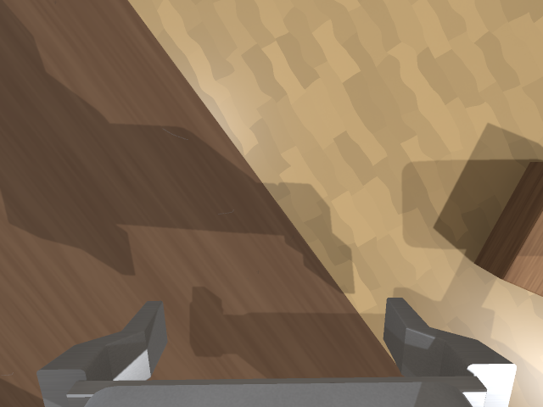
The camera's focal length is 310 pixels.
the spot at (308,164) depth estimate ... 15.5 cm
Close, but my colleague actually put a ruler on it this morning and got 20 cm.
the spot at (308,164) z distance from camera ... 20 cm
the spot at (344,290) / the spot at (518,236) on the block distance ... 10.5 cm
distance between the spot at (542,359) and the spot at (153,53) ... 32.6 cm
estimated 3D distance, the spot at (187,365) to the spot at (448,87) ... 26 cm
